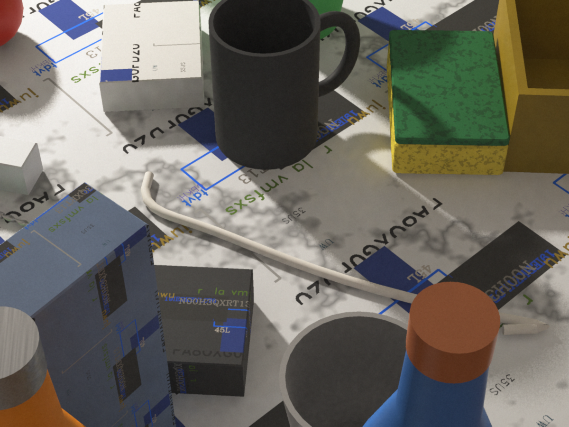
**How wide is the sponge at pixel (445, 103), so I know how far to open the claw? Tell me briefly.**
The width of the sponge at pixel (445, 103) is 77 millimeters.

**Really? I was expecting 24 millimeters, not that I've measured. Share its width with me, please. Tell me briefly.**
The sponge at pixel (445, 103) has a width of 77 millimeters.

